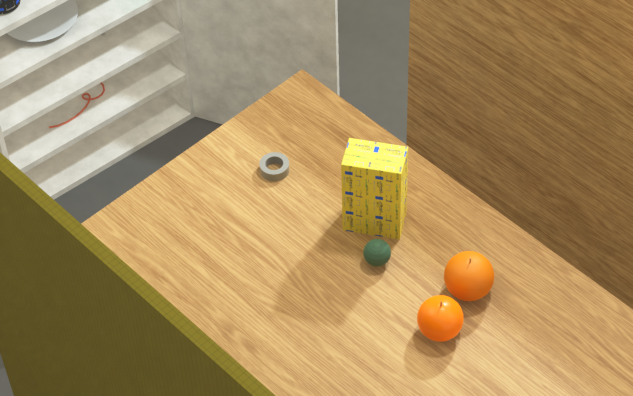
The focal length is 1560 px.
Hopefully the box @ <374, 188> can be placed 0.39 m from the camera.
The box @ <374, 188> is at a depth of 2.58 m.
